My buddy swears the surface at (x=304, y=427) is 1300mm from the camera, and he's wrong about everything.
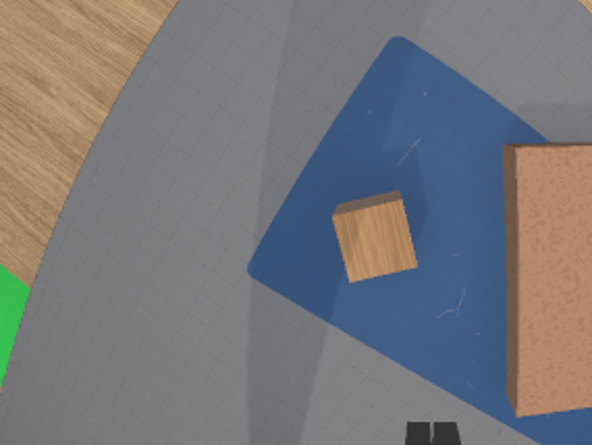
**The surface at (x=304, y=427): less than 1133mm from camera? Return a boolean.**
True

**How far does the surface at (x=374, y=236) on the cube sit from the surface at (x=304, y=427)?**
About 230mm

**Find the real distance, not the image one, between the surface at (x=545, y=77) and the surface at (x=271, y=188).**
About 251mm

